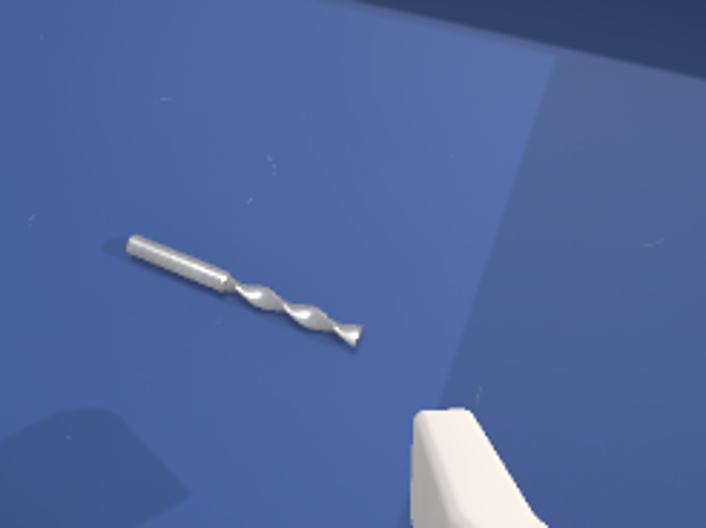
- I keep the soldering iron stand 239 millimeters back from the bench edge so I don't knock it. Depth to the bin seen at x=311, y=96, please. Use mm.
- 191 millimeters
